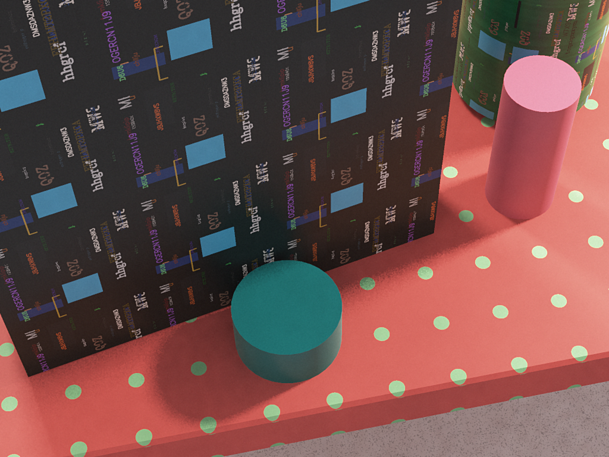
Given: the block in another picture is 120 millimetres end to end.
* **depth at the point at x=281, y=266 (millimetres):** 549
